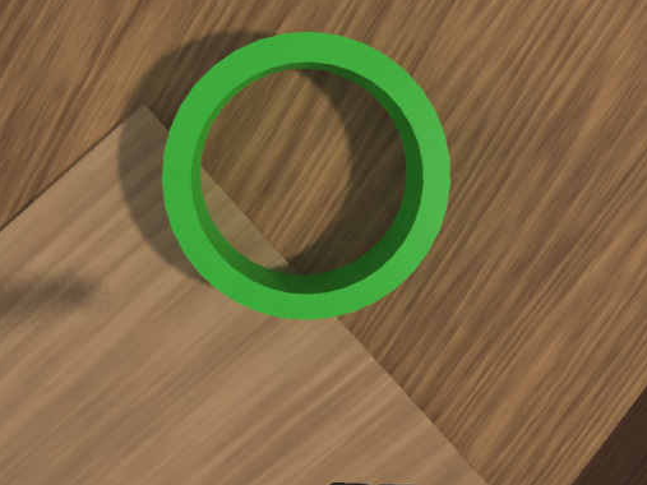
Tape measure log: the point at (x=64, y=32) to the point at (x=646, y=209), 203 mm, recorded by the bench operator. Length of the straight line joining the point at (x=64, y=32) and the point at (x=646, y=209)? 203 mm
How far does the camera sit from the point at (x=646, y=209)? ~199 mm
